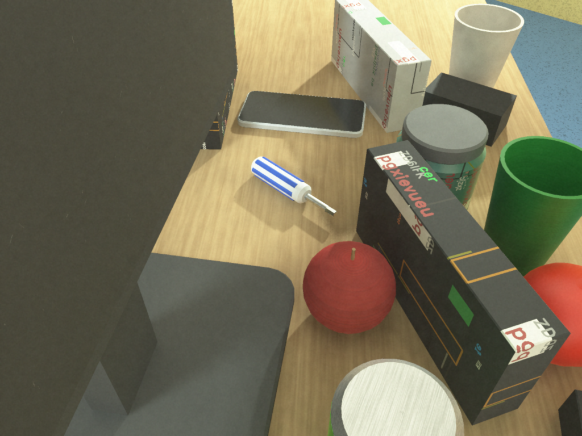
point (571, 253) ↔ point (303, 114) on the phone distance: 0.304 m
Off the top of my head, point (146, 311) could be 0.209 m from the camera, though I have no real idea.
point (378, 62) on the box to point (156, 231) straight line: 0.339 m
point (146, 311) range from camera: 0.339 m
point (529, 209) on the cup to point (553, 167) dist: 0.064 m
